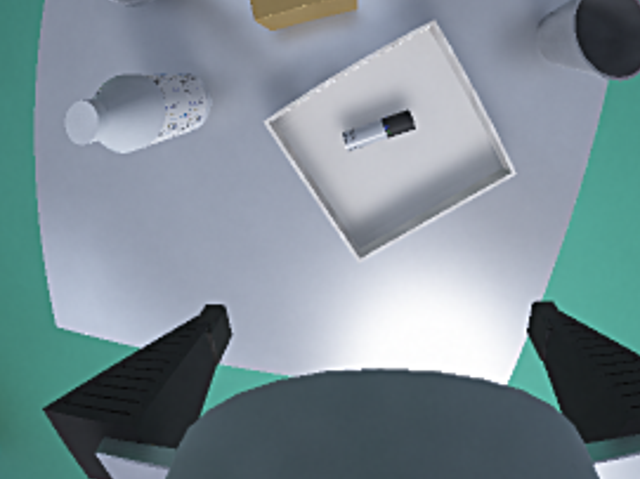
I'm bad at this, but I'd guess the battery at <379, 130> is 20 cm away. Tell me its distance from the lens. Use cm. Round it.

39

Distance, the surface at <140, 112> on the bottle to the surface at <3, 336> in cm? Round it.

210

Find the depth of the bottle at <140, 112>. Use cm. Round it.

29

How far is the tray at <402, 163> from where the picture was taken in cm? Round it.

42

